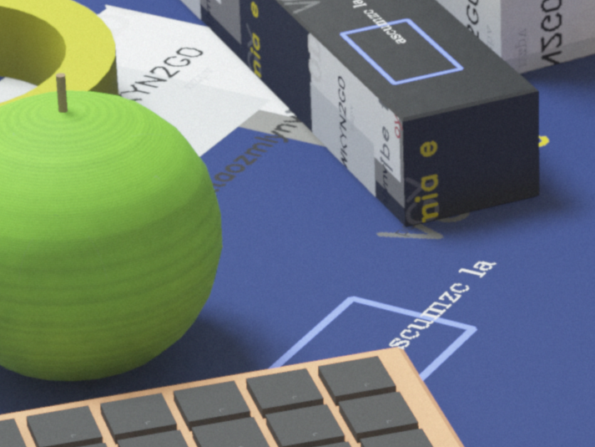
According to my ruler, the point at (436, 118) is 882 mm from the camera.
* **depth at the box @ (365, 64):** 904 mm.
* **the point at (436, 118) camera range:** 882 mm.
